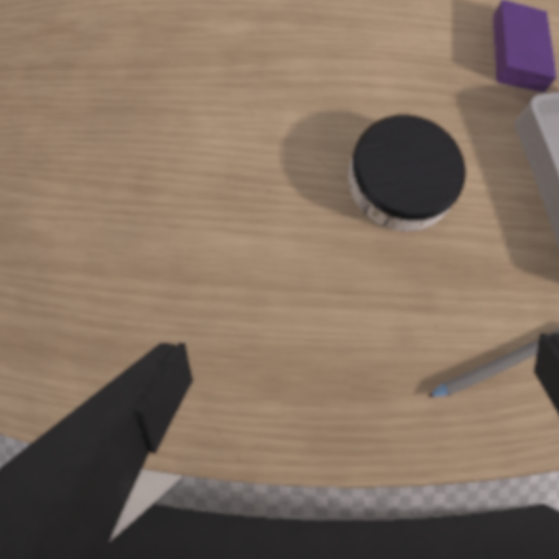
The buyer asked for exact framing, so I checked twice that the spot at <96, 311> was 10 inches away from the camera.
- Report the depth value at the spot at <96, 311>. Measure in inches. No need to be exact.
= 10
